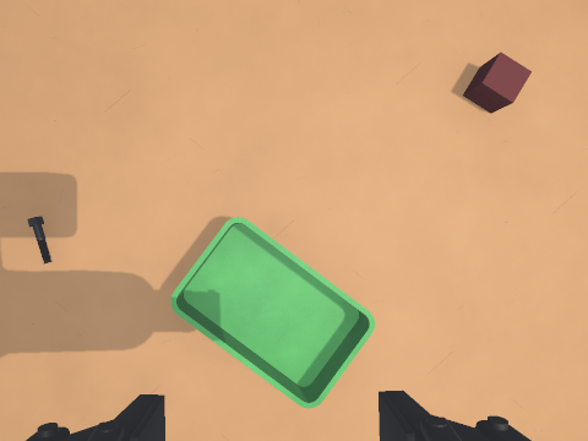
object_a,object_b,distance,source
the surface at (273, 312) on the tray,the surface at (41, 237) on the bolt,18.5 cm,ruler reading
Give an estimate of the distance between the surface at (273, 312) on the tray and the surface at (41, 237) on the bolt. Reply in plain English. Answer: 18.5 cm
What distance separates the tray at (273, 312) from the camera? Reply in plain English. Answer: Depth: 30.4 cm.
